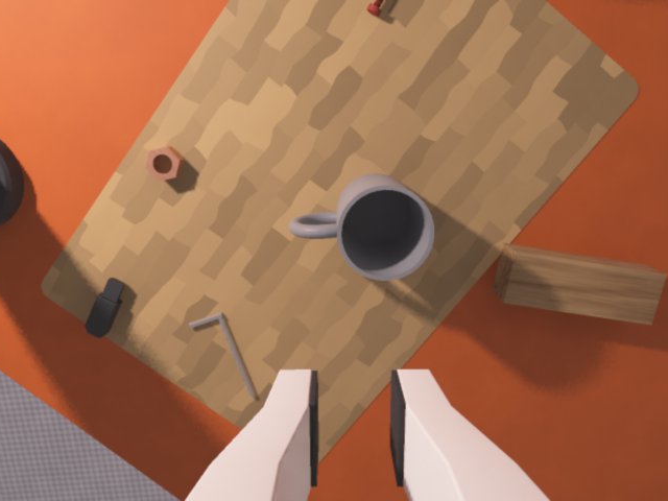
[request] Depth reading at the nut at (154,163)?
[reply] The depth is 44 cm.
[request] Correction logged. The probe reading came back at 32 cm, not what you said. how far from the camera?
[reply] The depth is 32 cm.
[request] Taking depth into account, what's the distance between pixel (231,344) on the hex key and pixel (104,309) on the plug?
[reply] I get 8 cm.
